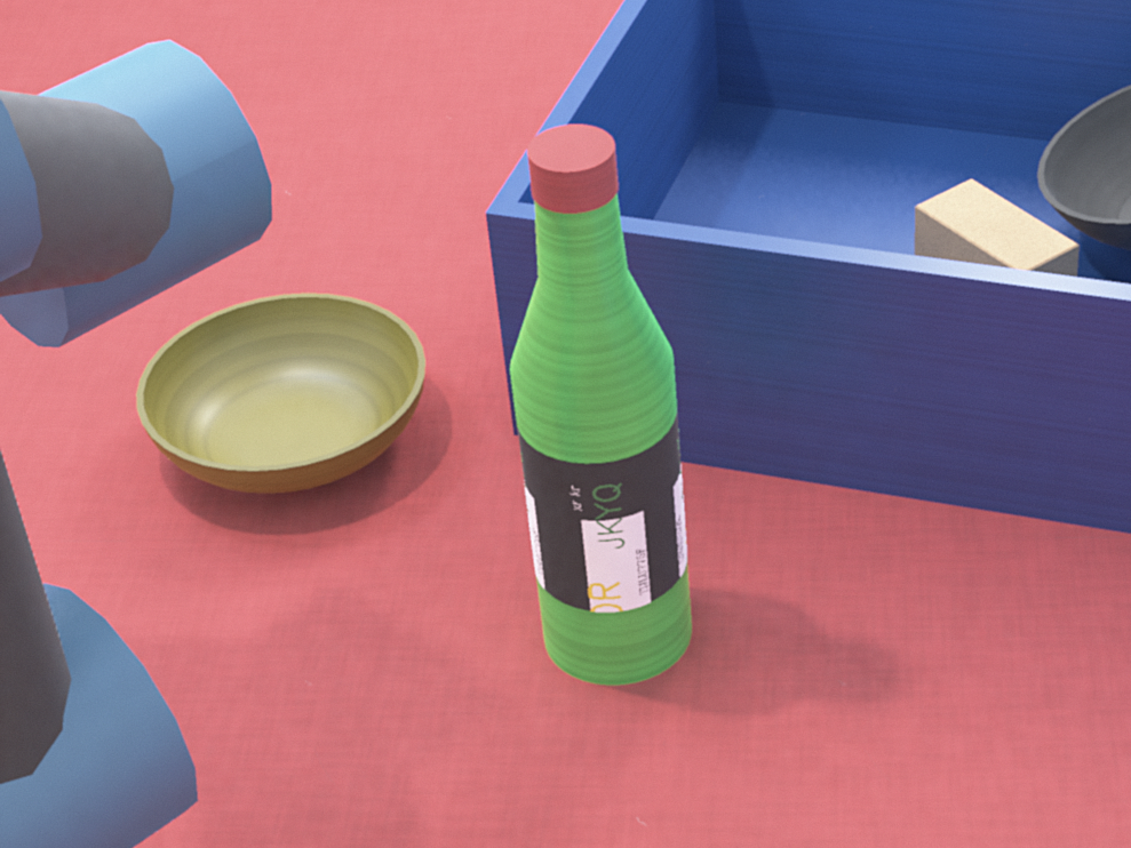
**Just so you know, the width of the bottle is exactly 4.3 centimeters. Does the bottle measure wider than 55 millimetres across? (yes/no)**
No

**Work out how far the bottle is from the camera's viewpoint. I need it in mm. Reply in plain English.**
613 millimetres.

